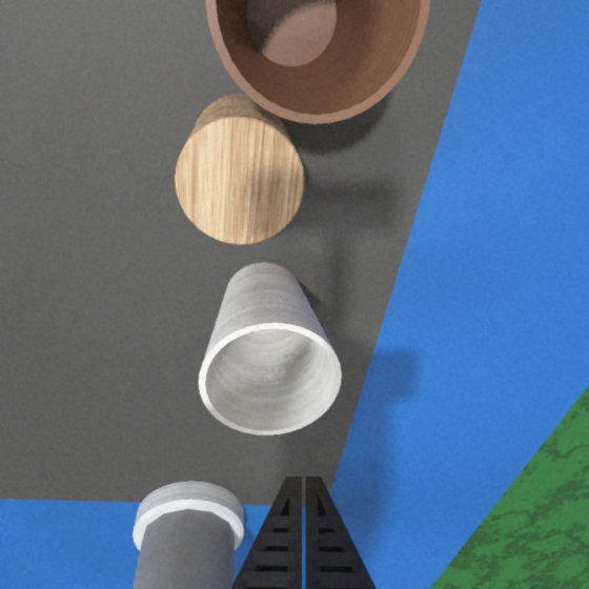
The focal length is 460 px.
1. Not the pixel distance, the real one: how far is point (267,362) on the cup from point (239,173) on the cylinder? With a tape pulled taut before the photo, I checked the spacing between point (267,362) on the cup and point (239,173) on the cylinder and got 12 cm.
Straight line: 12 cm.
